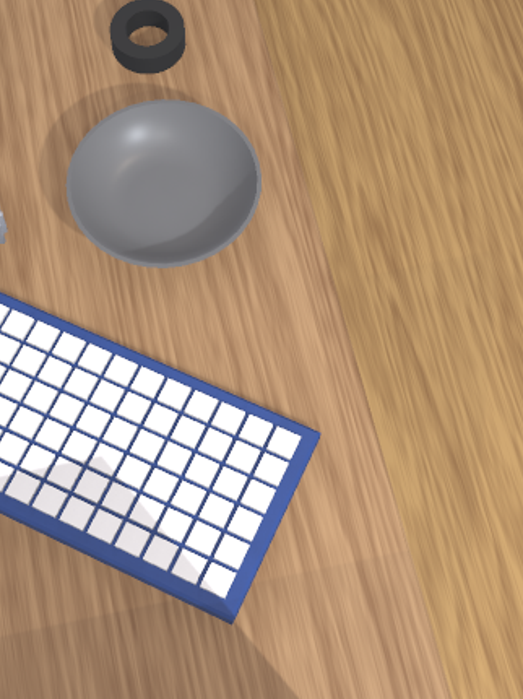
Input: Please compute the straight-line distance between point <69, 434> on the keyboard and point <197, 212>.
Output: about 18.4 centimetres
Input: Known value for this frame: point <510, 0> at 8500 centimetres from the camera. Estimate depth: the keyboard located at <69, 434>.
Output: about 87.6 centimetres
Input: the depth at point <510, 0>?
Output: It looks closer to 187 centimetres, so I'd double-check that 8500 centimetres.
